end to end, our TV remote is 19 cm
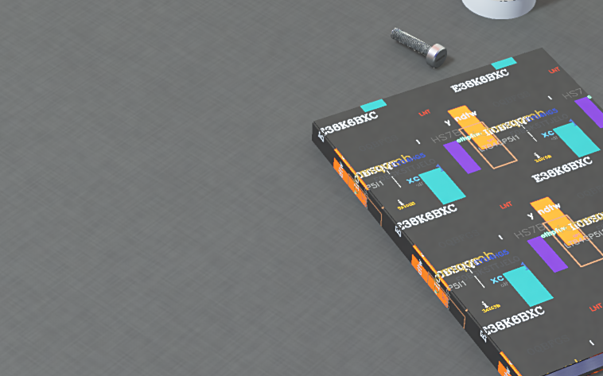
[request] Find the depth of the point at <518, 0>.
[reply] about 142 cm
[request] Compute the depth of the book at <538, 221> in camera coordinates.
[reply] about 125 cm
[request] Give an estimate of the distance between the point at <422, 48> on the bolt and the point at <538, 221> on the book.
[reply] about 18 cm
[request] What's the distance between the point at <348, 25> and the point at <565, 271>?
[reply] about 28 cm
